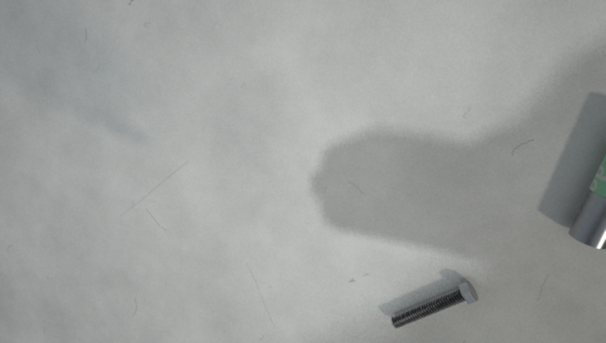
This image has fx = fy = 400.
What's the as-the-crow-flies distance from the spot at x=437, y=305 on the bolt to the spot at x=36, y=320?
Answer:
That's roughly 300 mm.
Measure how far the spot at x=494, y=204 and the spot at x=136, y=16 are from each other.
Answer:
About 199 mm.
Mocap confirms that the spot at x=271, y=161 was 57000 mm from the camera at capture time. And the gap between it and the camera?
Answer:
It looks closer to 207 mm, so I'd double-check that 57000 mm.
